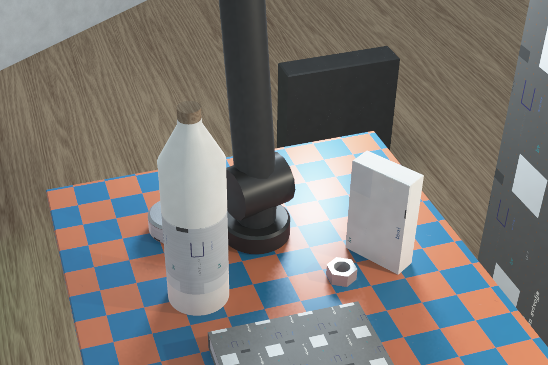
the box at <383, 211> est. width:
10.2cm
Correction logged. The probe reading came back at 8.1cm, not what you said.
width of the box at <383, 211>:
8.1cm
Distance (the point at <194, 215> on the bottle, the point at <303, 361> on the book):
18.4cm
